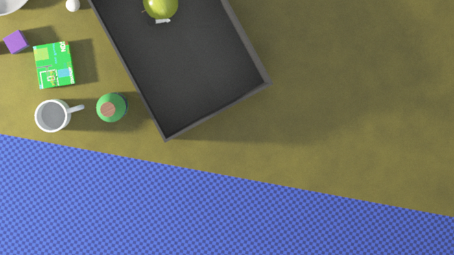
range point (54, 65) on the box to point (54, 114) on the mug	0.1 m.
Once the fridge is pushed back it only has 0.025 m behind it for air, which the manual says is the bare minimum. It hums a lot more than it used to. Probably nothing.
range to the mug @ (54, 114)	2.1 m.
